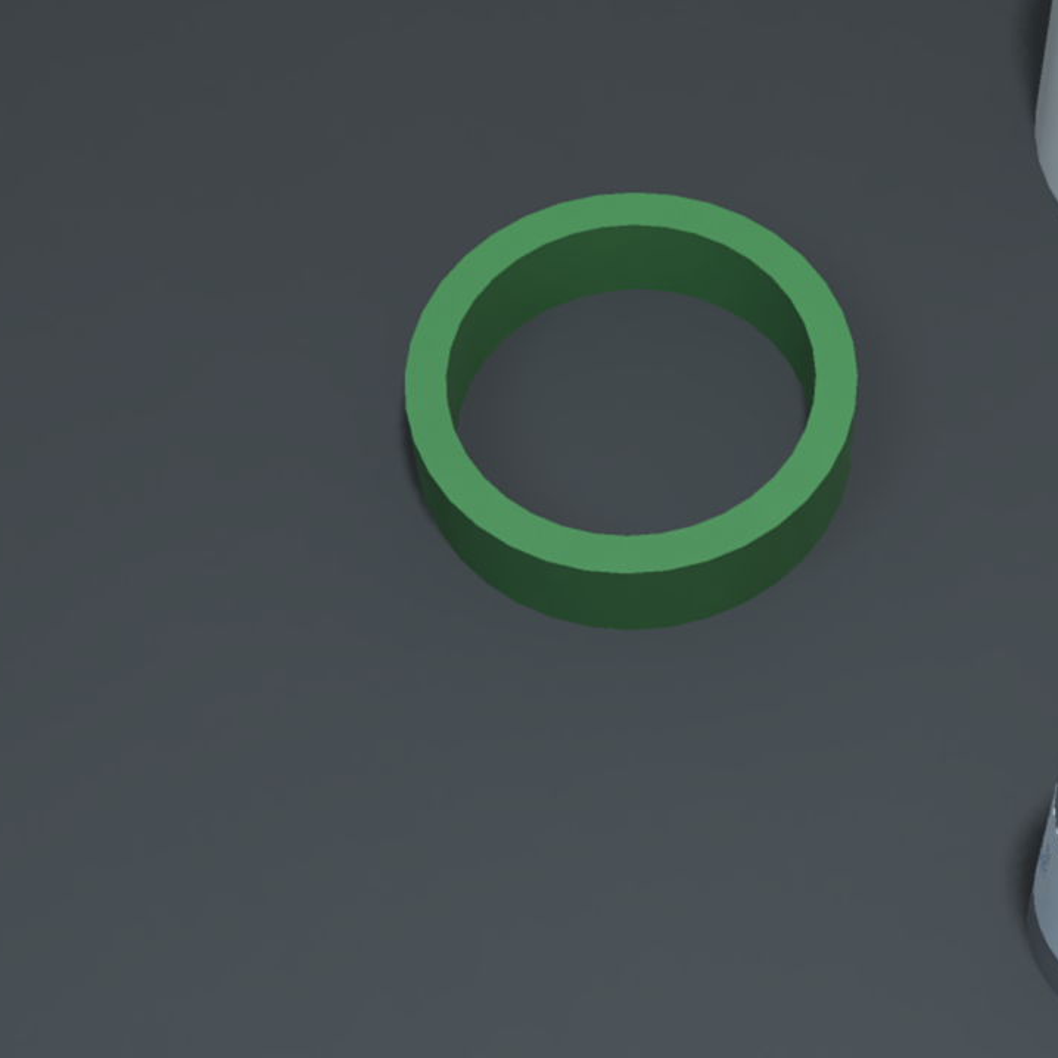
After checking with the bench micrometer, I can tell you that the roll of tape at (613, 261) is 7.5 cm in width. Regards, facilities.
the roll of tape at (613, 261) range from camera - 49.9 cm
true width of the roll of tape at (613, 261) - 7.5 cm
